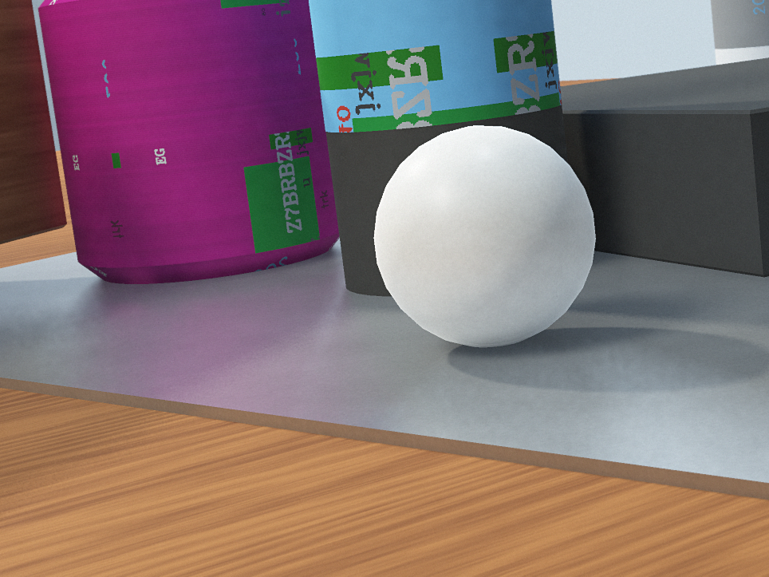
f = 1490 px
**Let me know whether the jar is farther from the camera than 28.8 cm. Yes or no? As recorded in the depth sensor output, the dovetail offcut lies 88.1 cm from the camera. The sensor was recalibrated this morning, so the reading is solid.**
yes

